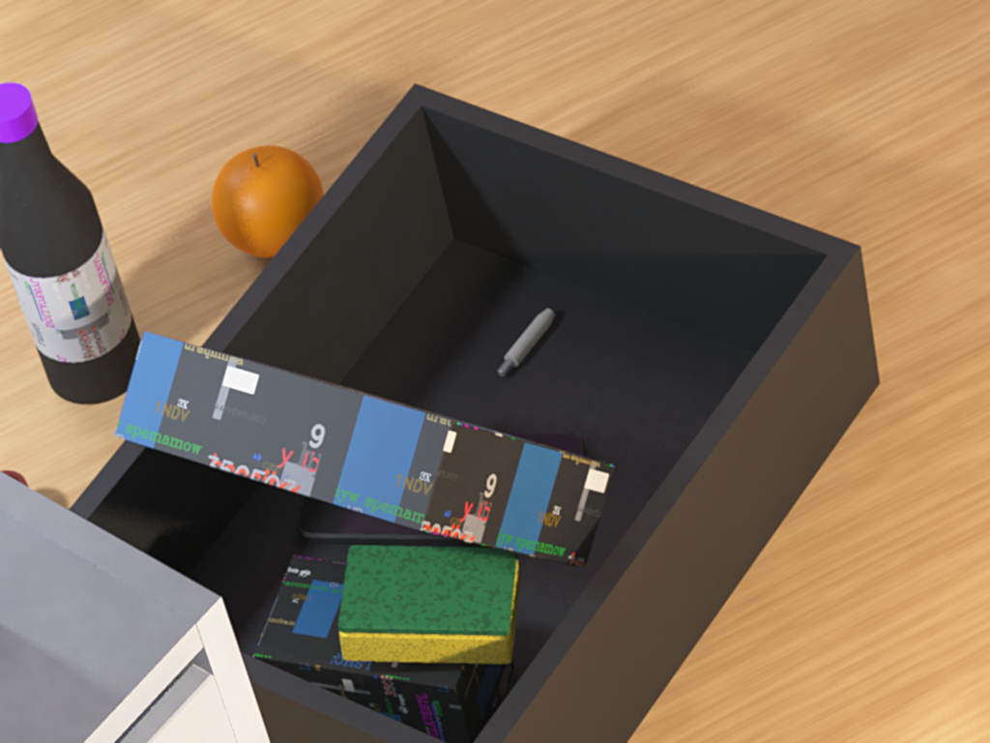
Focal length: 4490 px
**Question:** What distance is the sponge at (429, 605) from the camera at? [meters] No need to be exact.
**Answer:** 2.4 m

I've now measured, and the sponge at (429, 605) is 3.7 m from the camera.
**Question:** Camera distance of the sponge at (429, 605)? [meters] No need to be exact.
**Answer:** 3.7 m

